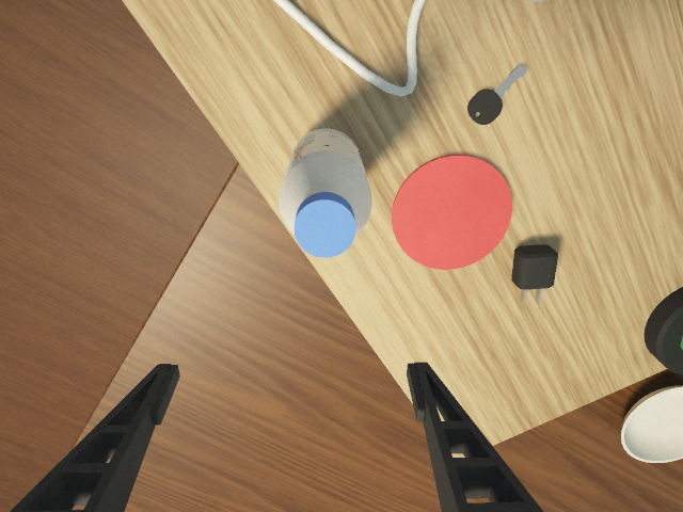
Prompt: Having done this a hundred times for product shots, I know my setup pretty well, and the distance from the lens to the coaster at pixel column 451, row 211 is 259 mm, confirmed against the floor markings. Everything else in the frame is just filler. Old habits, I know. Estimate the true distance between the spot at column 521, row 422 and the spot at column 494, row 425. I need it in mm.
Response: 20 mm.

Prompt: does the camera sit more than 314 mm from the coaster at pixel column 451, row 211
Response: Nope.

